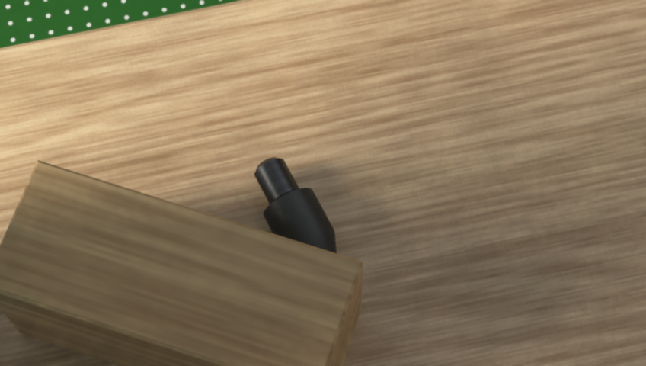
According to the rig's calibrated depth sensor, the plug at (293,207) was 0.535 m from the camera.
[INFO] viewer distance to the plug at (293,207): 0.535 m
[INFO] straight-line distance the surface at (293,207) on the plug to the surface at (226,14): 0.104 m
